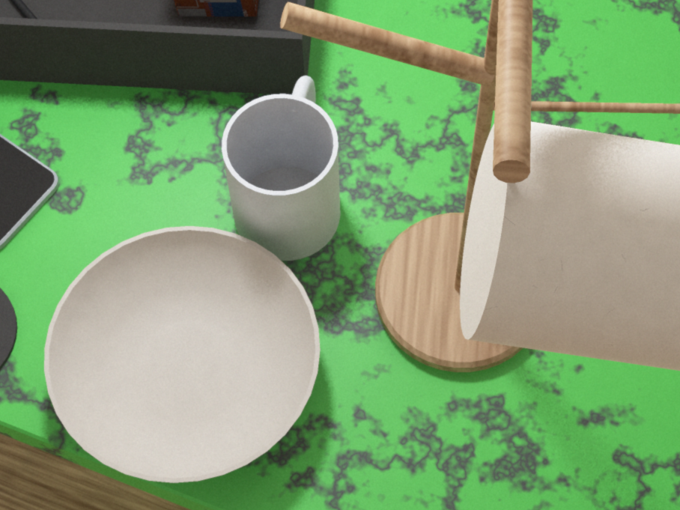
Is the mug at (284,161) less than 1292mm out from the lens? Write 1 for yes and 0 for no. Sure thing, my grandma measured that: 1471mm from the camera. 0
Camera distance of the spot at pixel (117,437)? 1344mm.
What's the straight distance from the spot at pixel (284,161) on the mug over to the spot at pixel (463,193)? 179mm.
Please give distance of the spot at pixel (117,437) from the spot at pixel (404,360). 274mm.
